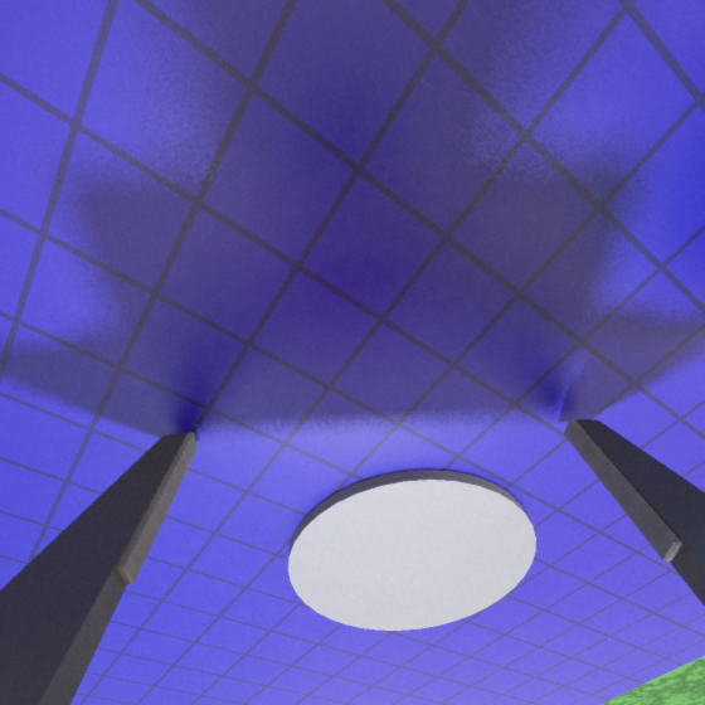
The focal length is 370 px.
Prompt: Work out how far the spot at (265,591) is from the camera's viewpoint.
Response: approximately 146 millimeters

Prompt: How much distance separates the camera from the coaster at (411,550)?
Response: approximately 132 millimeters

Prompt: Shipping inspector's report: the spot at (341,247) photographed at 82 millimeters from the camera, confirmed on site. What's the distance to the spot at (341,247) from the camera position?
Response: 82 millimeters

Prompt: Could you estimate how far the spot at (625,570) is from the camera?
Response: approximately 150 millimeters

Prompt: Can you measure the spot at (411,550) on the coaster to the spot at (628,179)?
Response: approximately 124 millimeters

